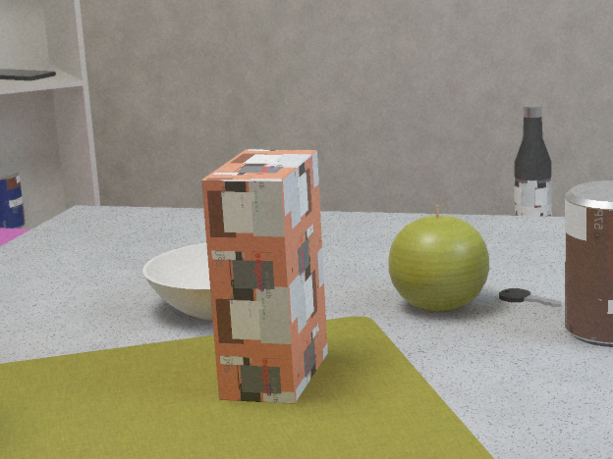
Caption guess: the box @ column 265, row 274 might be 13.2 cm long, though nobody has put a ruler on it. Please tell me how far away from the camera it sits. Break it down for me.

Actual span ≈ 17.4 cm
Edge pixels: (258, 150), (272, 402)
Span in the image = sqrt((272 - 258)^2 + (402 - 150)^2) = 252 px
Focal length ≈ 1200 px
Distance from the camera = focal length * actual span / span in the image = 1200 * 17.4 / 252 = 82.9 cm
